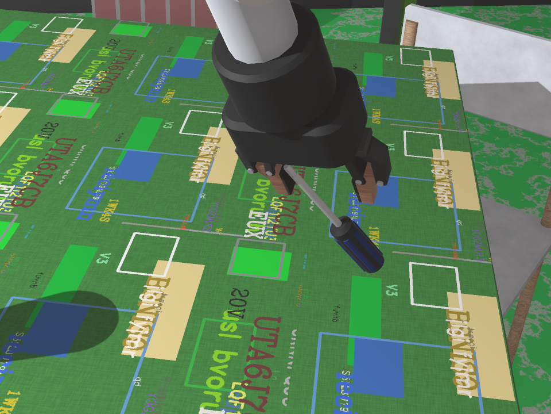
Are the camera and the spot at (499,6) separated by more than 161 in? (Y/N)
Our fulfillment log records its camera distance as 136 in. N
